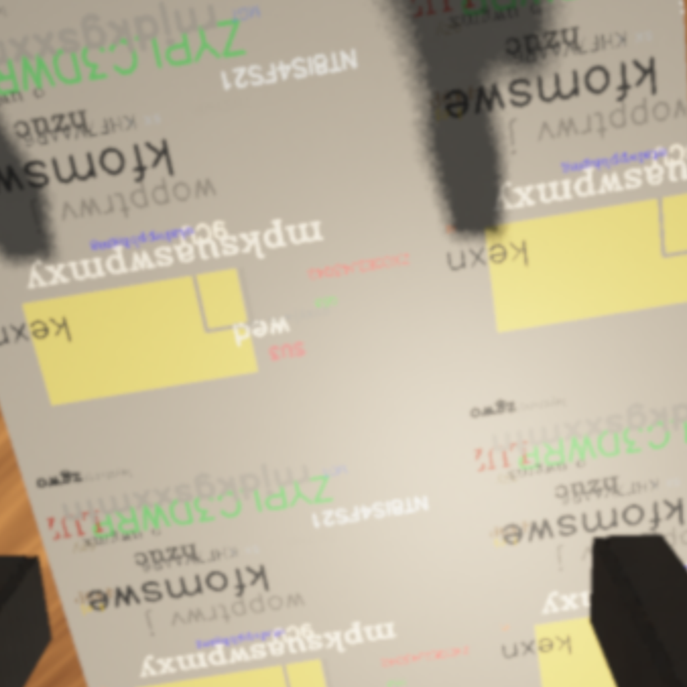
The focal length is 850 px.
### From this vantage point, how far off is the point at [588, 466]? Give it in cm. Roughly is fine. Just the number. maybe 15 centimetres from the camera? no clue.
20

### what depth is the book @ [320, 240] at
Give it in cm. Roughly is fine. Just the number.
19

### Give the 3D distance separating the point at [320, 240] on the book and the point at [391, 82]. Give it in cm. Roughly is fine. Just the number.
4

